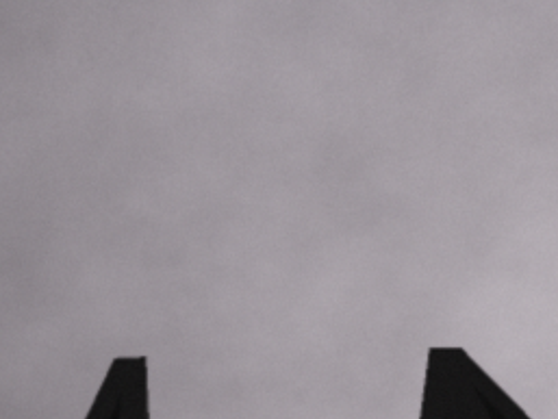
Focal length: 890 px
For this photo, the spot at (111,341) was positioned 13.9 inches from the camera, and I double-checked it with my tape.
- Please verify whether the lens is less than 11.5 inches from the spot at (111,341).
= No
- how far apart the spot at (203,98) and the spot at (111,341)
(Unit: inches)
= 4.4
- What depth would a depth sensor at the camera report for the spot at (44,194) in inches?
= 12.5
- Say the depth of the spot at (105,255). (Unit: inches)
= 13.1
